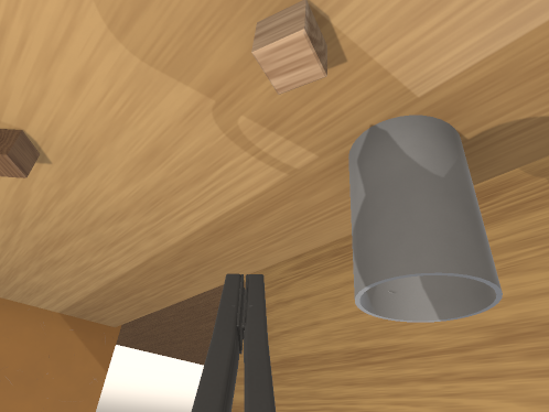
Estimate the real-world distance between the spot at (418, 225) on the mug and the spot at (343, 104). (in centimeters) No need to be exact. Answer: 10 centimetres
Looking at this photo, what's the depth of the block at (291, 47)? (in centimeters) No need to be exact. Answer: 19 centimetres
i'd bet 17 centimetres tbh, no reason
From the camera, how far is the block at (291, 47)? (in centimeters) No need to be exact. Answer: 19 centimetres
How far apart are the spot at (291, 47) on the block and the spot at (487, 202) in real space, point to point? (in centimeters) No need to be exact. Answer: 56 centimetres
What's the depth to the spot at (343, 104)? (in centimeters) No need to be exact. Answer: 25 centimetres
